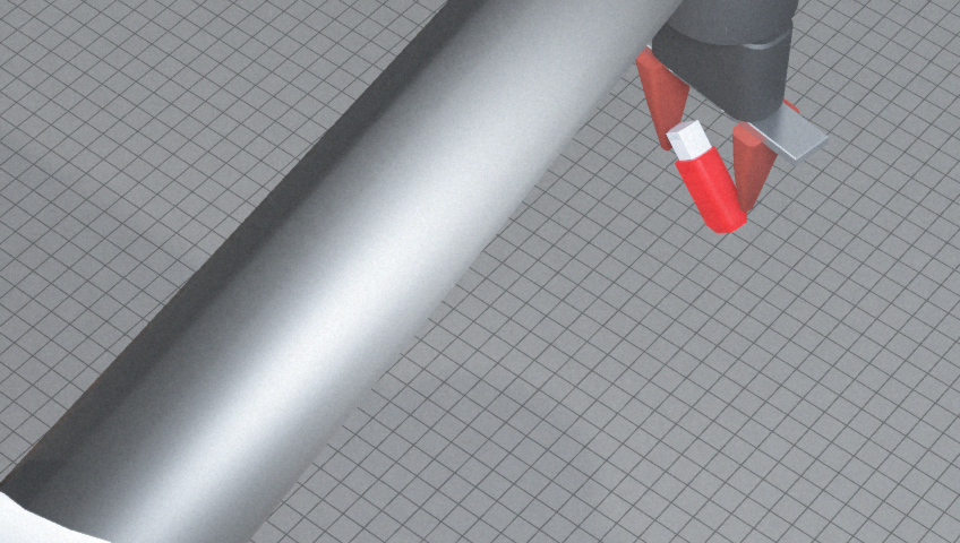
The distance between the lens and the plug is 130 centimetres.
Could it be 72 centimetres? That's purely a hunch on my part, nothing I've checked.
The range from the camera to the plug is 130 centimetres.
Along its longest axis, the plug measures 6 centimetres.
